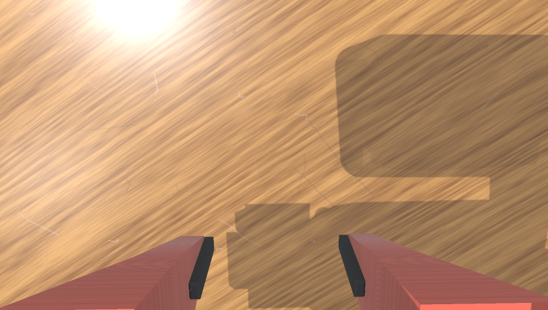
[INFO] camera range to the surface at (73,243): 0.15 meters
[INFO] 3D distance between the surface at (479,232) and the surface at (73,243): 0.15 meters
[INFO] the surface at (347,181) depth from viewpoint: 0.14 meters
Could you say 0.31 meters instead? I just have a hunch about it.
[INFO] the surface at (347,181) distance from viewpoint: 0.14 meters
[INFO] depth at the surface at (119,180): 0.14 meters
